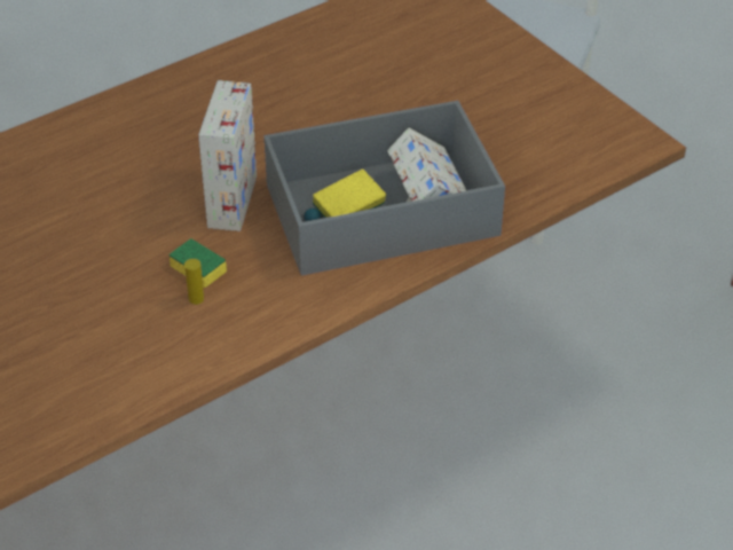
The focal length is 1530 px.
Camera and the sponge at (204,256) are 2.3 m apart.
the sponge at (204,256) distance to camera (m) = 2.3
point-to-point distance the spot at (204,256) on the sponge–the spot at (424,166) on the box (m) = 0.36
